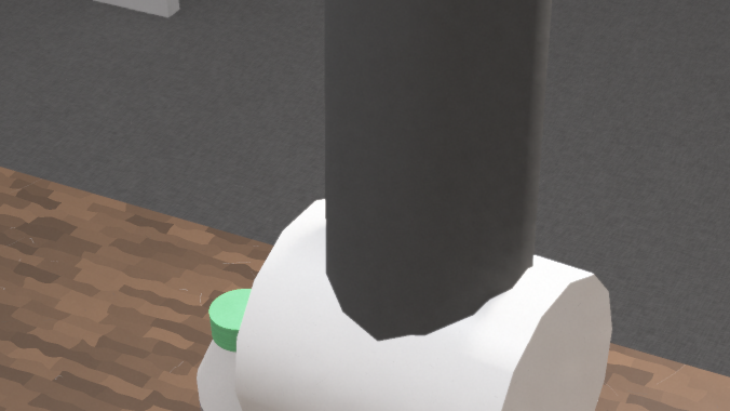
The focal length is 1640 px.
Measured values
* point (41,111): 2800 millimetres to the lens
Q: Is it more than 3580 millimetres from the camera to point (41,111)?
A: No
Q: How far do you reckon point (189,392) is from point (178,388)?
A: About 7 millimetres
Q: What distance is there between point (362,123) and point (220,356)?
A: About 190 millimetres
